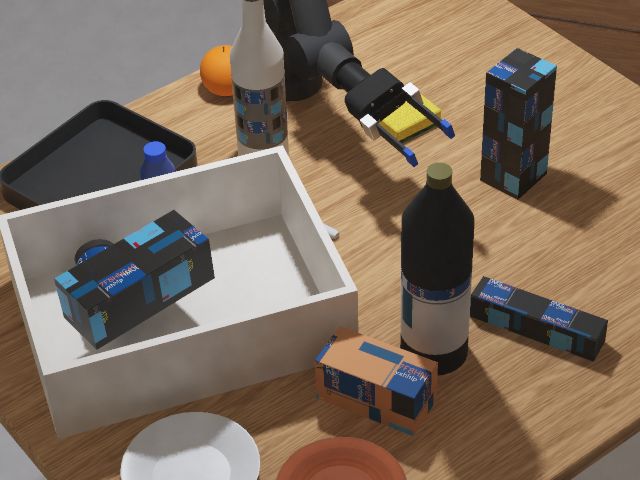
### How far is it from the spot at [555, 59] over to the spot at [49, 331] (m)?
0.93

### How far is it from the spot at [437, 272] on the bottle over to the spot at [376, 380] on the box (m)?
0.15

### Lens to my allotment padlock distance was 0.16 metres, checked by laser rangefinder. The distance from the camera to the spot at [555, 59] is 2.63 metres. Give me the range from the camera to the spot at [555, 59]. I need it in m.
2.63

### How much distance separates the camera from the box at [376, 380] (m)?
2.03

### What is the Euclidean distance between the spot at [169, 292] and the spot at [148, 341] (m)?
0.12

